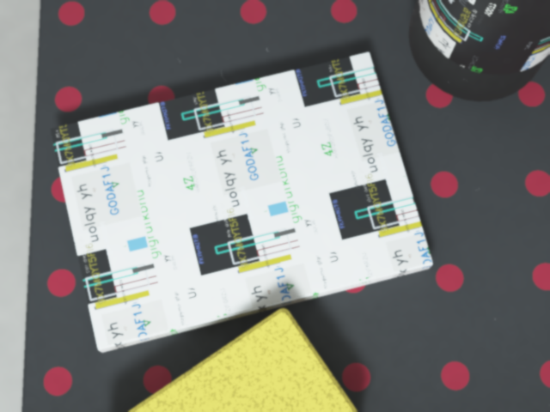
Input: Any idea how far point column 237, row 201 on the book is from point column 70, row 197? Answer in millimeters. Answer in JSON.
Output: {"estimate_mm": 86}
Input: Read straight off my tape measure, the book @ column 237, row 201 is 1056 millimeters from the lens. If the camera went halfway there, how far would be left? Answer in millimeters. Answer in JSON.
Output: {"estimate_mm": 528}
